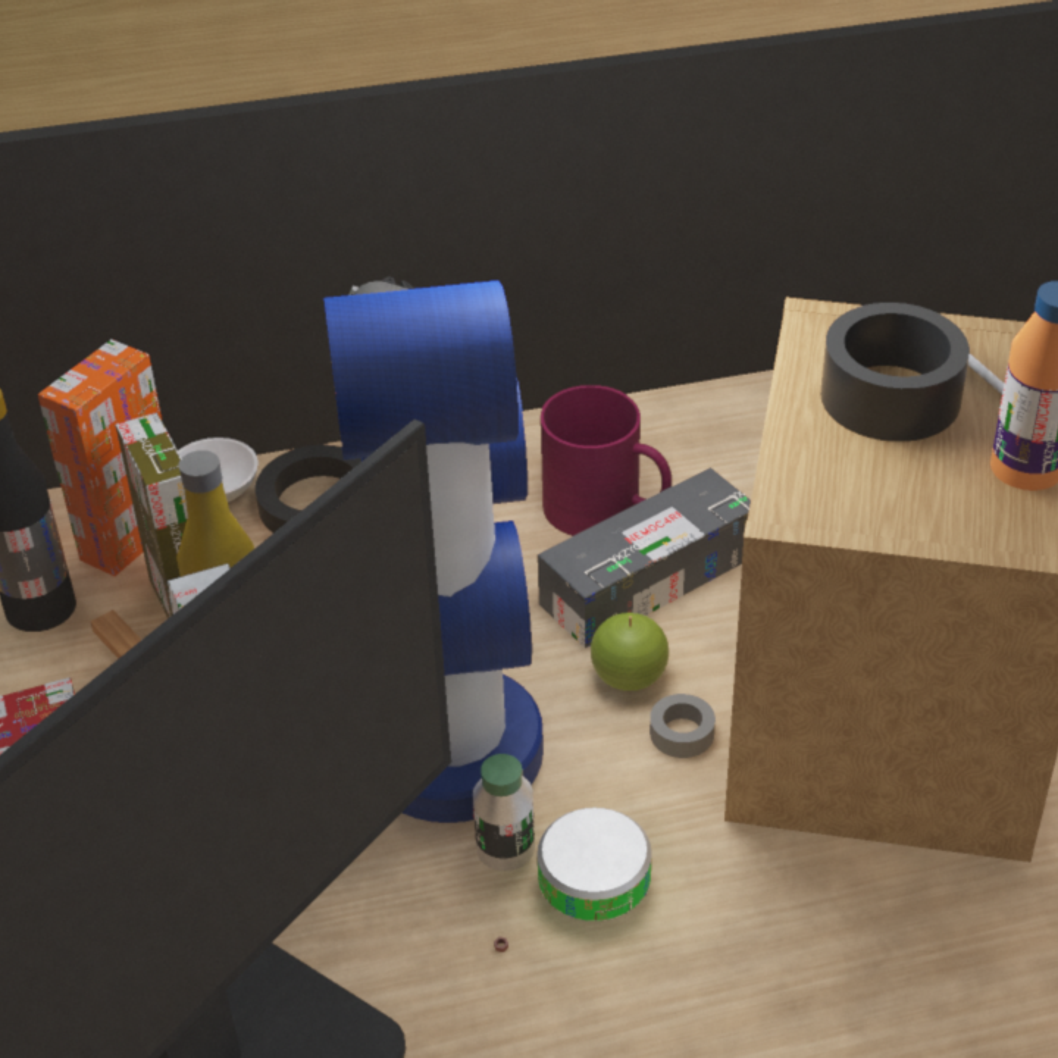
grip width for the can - 0.08 m.
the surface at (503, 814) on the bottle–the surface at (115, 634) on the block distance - 0.42 m.
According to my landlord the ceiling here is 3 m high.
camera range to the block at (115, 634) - 1.59 m.
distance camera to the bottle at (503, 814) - 1.38 m.
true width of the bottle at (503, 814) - 0.04 m.
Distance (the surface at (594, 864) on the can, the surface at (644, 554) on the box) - 0.31 m.
